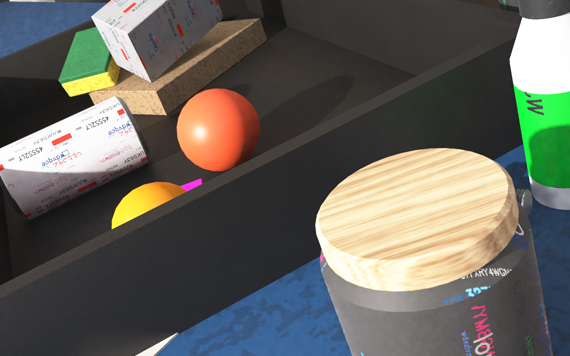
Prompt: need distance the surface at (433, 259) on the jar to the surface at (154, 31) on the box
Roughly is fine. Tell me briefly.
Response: My estimate is 53 centimeters.

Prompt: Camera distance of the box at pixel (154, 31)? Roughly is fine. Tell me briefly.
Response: Roughly 70 centimeters.

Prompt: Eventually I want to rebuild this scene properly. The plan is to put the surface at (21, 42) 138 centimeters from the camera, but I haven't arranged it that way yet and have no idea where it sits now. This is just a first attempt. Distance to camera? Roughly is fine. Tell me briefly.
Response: Looks like 131 centimeters.

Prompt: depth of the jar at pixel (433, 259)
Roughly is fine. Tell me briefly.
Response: 24 centimeters or so.

